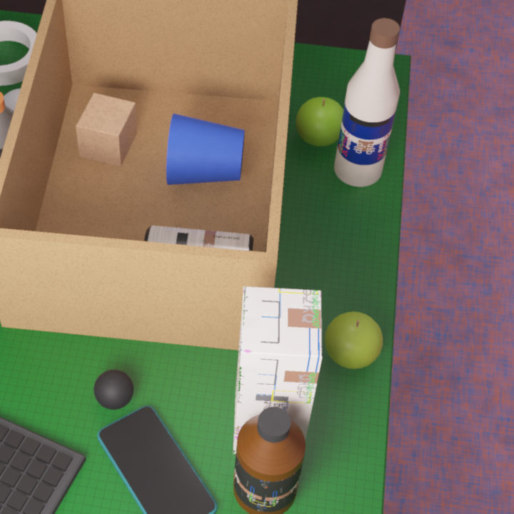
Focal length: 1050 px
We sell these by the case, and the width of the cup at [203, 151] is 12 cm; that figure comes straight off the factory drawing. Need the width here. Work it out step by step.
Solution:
True size ≈ 12.0 cm (given)
There's nothing to calculate: the width is 12.0 cm.
